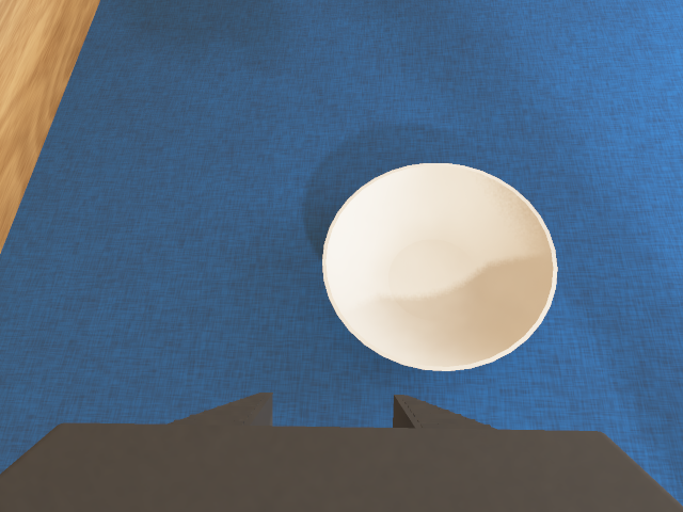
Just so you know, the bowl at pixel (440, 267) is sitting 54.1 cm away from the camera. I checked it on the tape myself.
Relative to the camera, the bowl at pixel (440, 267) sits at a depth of 54.1 cm.
